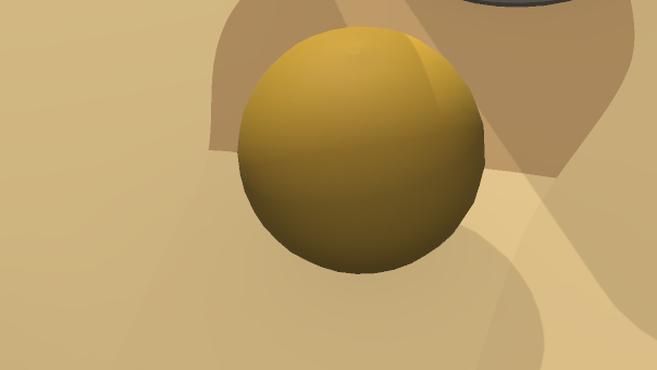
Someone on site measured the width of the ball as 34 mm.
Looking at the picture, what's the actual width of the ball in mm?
34 mm
